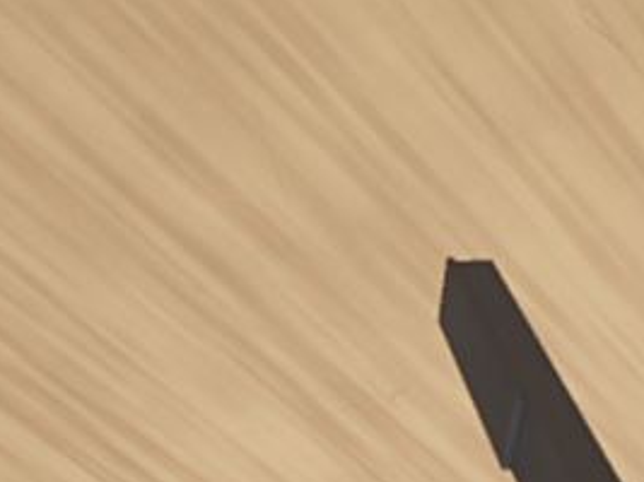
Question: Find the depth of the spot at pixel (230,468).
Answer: 239 mm.

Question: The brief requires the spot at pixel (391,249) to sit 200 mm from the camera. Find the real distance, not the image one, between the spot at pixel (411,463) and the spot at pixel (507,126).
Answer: 103 mm.

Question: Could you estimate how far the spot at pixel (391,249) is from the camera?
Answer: 204 mm.

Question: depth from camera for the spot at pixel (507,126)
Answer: 189 mm.

